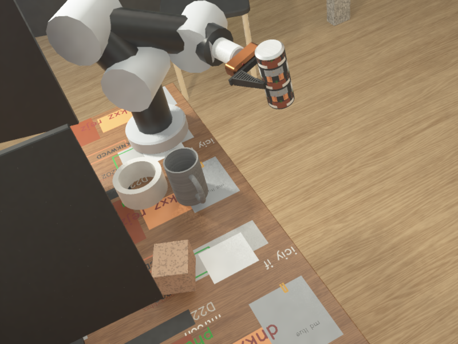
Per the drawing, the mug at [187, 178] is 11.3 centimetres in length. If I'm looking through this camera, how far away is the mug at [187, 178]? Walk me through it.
True span ≈ 11.3 cm (as stated)
Endpoints: (176, 148), (194, 205)
Span in the image = sqrt((194 - 176)^2 + (205 - 148)^2) = 60 px
Focal length ≈ 470 px
Distance from the camera = focal length * true span / span in the image = 470 * 11.3 / 60 = 88.5 cm
